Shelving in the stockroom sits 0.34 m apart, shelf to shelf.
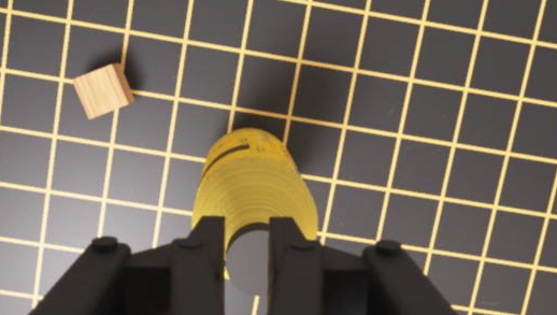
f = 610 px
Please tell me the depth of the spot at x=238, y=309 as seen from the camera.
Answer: 0.483 m.
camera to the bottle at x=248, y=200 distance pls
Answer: 0.298 m.
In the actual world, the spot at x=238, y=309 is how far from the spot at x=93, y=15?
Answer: 0.249 m.
